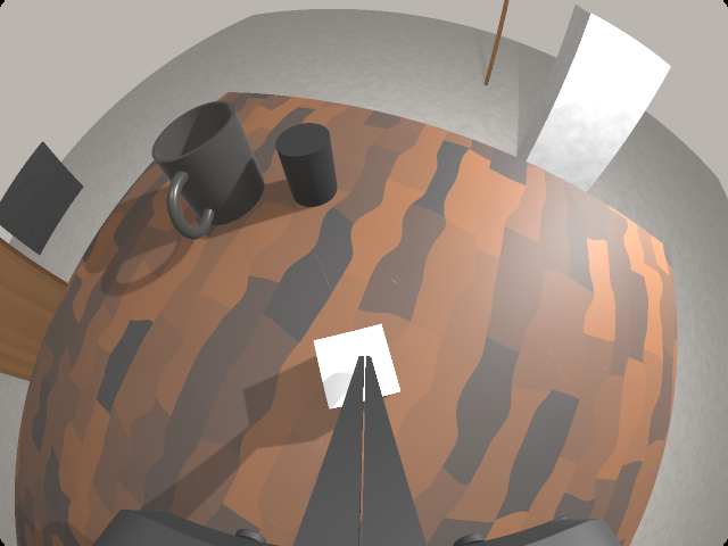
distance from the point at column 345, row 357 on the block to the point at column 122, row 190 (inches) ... 88.8
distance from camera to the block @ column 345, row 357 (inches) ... 5.5
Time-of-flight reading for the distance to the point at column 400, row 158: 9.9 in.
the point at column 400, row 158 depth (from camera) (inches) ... 9.9
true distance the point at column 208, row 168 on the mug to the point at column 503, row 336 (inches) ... 9.5
